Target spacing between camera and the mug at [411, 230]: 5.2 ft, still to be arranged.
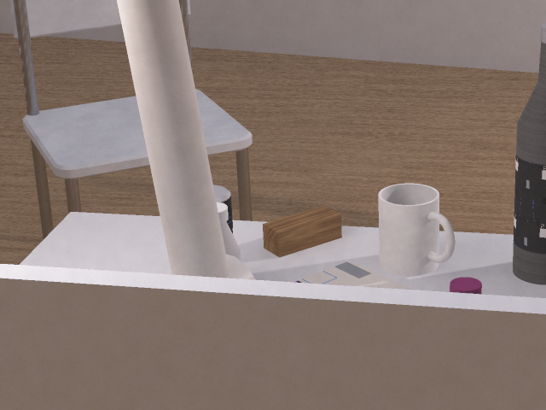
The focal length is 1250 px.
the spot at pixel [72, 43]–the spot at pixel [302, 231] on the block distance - 12.8 ft.
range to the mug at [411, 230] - 4.9 ft.
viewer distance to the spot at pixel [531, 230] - 4.8 ft.
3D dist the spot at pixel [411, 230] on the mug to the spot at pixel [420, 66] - 11 ft.
